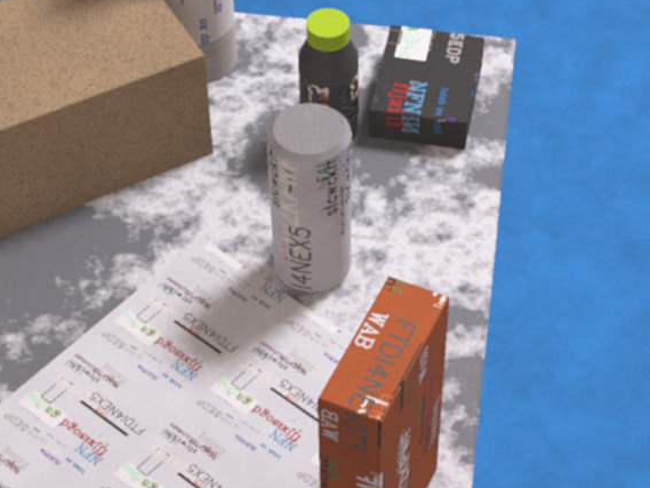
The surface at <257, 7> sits 2647 mm from the camera.
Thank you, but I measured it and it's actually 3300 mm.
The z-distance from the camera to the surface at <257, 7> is 3300 mm.
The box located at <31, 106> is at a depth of 1407 mm.
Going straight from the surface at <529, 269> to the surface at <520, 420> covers 317 mm.
